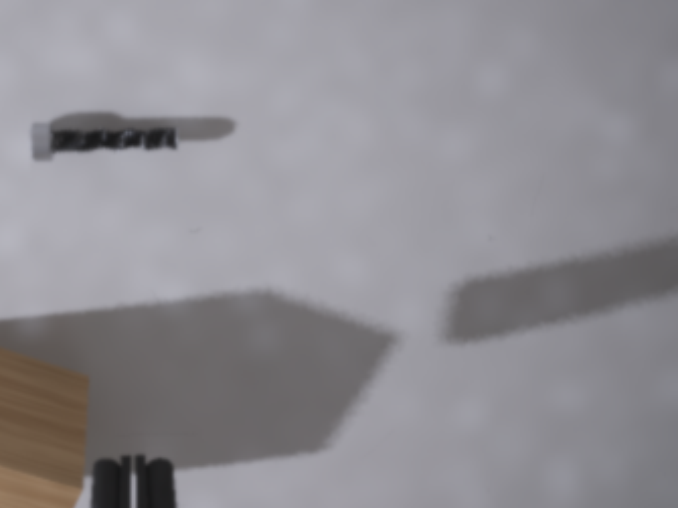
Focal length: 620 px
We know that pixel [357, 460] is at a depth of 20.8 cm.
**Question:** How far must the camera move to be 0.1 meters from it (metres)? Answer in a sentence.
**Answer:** It works out to 0.108 meters.

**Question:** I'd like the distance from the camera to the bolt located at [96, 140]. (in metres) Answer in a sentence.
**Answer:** The depth is 0.129 meters.

